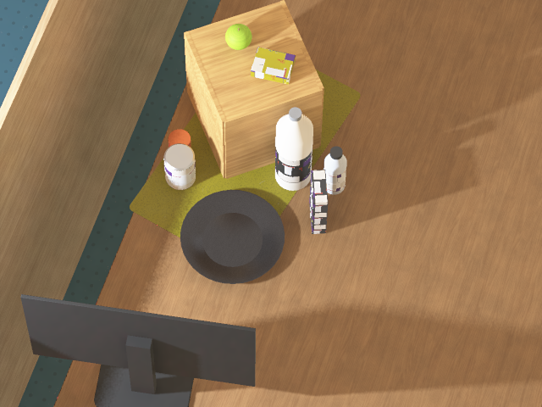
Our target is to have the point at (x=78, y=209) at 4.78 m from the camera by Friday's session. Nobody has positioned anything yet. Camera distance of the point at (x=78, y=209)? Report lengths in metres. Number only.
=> 6.21
